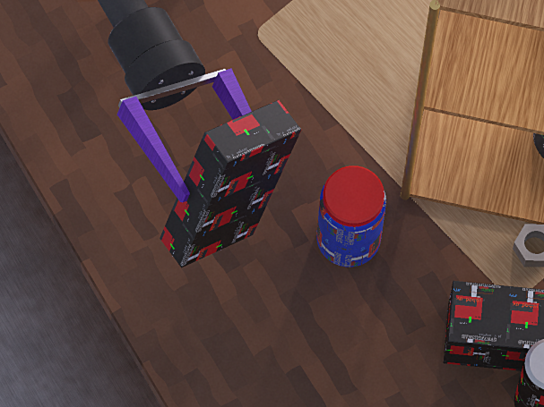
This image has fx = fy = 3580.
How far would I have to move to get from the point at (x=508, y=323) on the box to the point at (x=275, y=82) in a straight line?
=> around 1.2 ft
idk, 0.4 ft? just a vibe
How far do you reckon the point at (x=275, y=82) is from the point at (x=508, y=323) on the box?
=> around 1.2 ft
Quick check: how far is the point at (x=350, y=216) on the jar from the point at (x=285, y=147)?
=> around 0.3 ft
